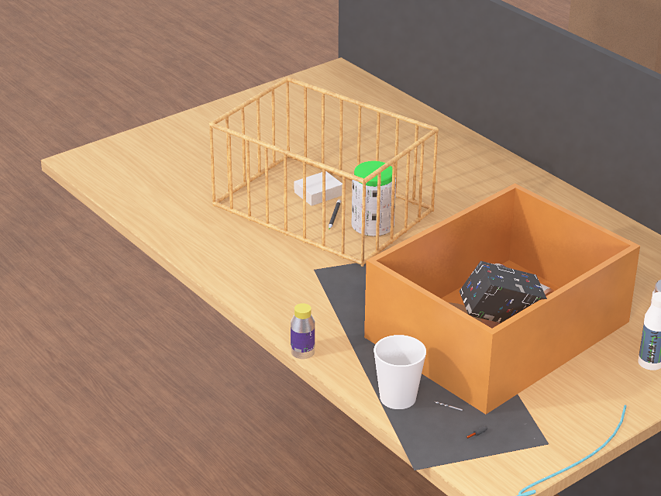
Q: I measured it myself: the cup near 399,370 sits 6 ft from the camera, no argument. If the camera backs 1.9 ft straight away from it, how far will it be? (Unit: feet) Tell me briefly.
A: That comes to 7.9 ft.
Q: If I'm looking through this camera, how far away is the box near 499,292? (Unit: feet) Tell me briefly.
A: Measured from the camera, the box near 499,292 is 6 ft away.
